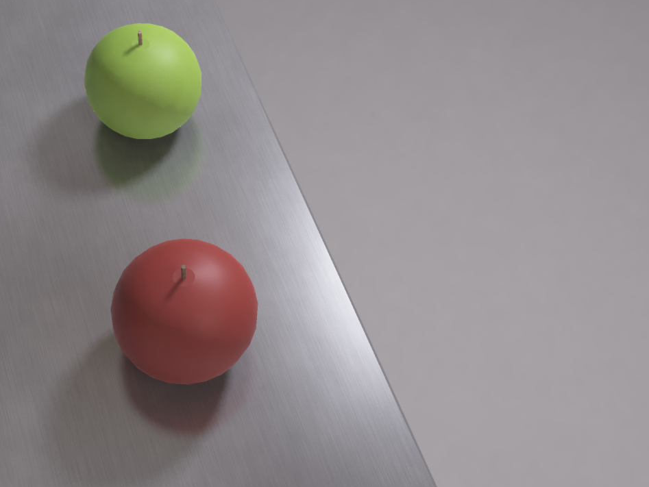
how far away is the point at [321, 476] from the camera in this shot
Approx. 0.541 meters.
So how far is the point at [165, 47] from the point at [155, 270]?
Approx. 0.161 meters.
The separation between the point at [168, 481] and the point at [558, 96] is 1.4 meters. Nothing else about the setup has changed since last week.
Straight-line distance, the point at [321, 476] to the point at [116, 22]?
Approx. 0.352 meters.
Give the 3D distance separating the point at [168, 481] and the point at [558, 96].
1.4 meters.
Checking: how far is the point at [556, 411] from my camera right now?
Approx. 1.445 meters.
